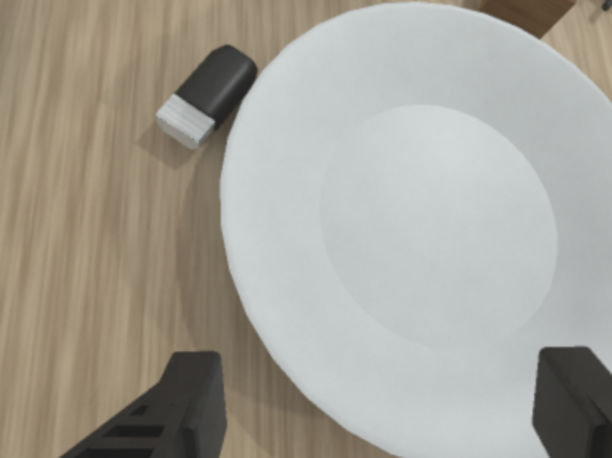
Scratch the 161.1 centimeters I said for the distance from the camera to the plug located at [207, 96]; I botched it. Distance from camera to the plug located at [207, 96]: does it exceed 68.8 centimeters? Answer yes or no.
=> No
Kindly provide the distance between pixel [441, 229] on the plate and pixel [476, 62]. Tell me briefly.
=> ~8.4 centimeters
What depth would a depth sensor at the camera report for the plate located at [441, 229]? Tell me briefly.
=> Its depth is about 23.4 centimeters.
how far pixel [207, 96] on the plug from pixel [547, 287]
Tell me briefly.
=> About 16.7 centimeters.
